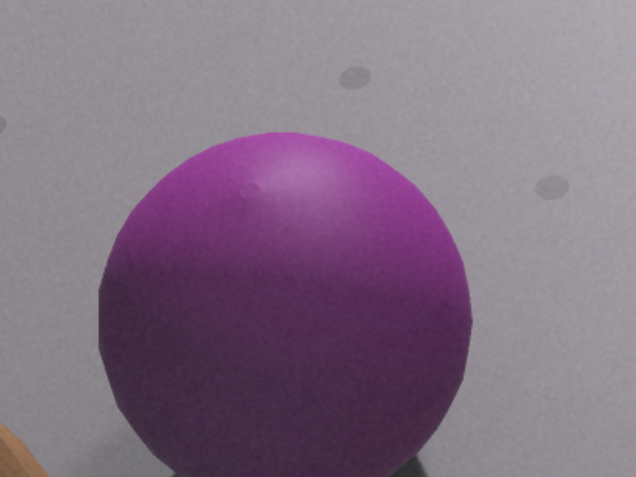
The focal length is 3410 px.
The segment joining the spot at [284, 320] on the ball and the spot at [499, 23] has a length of 12 centimetres.
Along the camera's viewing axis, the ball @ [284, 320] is 49 centimetres out.
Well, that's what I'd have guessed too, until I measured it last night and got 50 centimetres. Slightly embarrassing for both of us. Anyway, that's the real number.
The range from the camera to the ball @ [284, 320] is 50 centimetres.
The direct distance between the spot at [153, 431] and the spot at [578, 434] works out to 7 centimetres.
